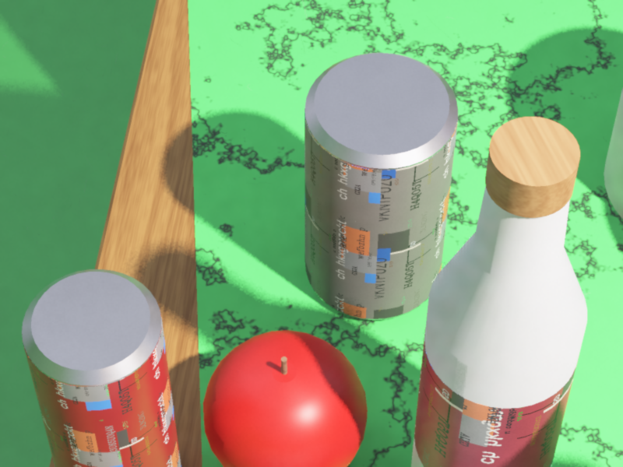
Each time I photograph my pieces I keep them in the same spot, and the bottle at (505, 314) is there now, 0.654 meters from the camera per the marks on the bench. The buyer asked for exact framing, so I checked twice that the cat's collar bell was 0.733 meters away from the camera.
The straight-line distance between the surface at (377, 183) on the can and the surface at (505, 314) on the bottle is 0.141 meters.
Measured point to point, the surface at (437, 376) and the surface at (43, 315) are 0.17 meters apart.
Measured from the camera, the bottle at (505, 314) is 0.654 meters away.
